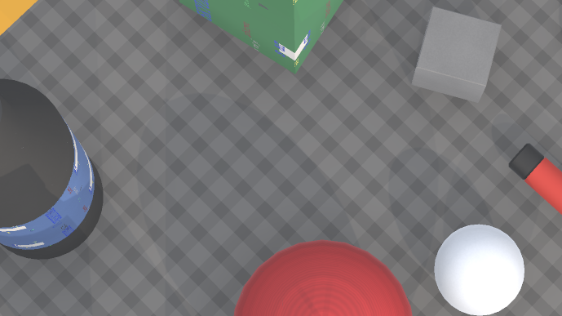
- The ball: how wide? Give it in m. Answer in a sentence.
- I'd estimate 0.042 metres.
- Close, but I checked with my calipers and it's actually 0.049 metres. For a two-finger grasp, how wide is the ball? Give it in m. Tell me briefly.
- 0.049 metres, as you mentioned.
